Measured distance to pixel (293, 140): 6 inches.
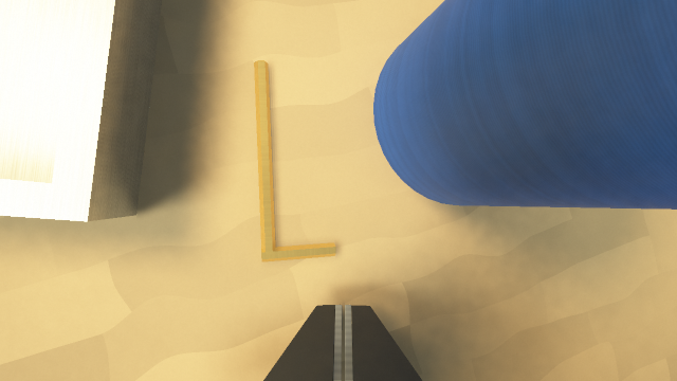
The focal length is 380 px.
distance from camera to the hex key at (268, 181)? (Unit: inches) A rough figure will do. 6
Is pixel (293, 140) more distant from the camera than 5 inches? yes
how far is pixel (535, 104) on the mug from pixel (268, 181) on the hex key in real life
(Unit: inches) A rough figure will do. 4
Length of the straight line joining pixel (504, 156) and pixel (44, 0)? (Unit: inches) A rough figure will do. 6
